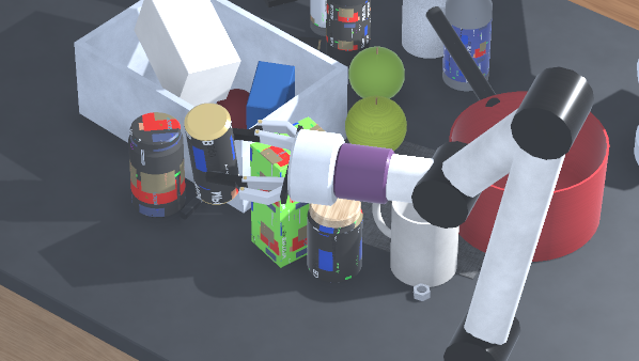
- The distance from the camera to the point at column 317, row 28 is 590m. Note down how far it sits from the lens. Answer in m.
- That 590m doesn't fit this picture. I'd estimate 3.63m.
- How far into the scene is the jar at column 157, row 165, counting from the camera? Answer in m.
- 3.28m.
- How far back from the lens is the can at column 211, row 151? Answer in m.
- 2.97m.
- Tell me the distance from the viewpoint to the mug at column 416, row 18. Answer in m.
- 3.56m.
